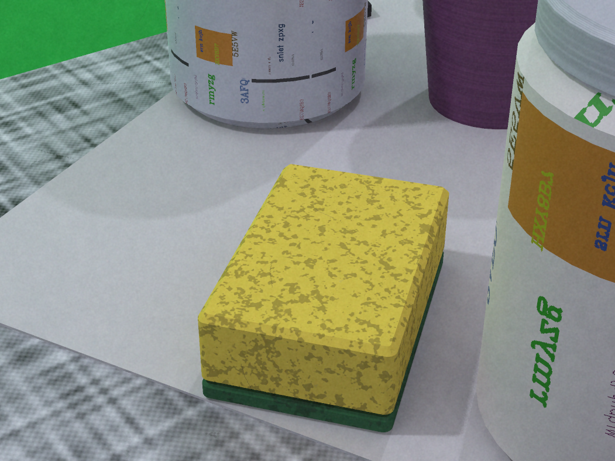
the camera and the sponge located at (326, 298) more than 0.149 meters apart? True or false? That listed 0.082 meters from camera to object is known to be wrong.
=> True
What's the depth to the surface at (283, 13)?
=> 0.429 meters
